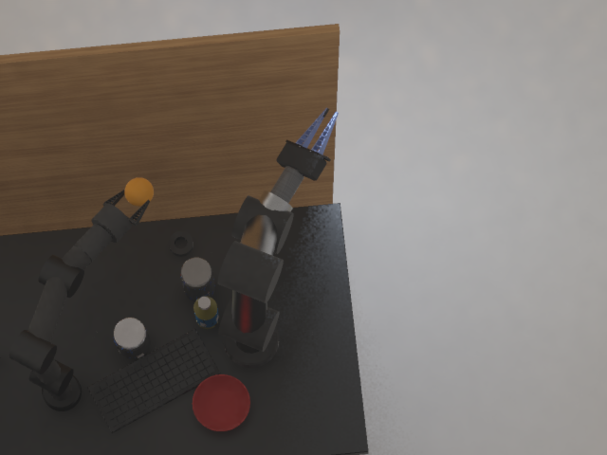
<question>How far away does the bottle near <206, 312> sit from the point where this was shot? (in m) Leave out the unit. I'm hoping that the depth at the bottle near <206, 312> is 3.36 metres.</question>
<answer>4.04</answer>
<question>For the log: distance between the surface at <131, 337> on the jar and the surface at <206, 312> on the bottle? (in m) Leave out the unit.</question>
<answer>0.19</answer>
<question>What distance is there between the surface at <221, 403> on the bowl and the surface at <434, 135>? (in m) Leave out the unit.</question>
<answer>1.34</answer>
